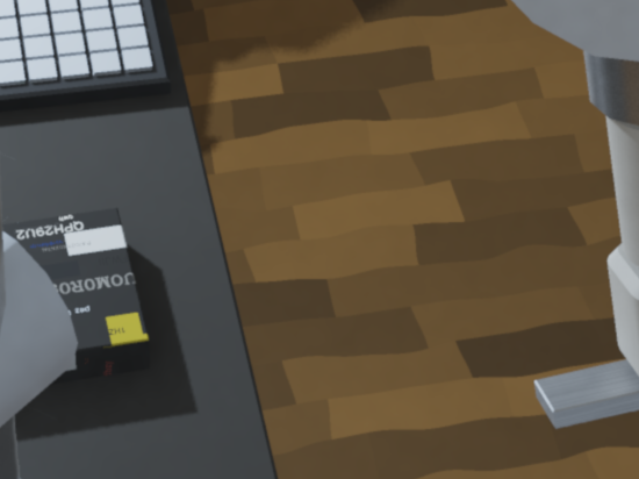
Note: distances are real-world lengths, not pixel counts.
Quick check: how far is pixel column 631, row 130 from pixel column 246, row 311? about 183.5 centimeters
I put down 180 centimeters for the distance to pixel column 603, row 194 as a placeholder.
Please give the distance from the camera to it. about 254.6 centimeters
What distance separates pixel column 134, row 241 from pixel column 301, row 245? about 122.8 centimeters
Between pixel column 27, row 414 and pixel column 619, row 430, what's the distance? about 125.4 centimeters
